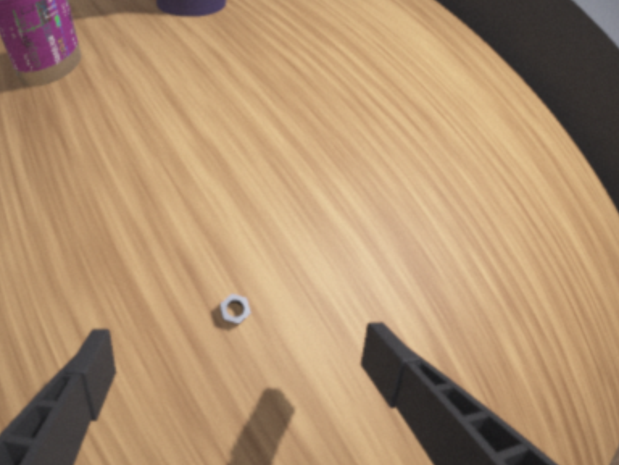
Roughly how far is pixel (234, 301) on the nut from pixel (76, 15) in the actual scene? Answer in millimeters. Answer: 308
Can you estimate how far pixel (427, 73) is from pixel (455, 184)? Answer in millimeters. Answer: 134
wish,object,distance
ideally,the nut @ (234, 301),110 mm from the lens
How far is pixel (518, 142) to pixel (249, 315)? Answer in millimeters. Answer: 314
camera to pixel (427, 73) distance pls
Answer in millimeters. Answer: 320
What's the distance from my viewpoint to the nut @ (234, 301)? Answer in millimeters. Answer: 166
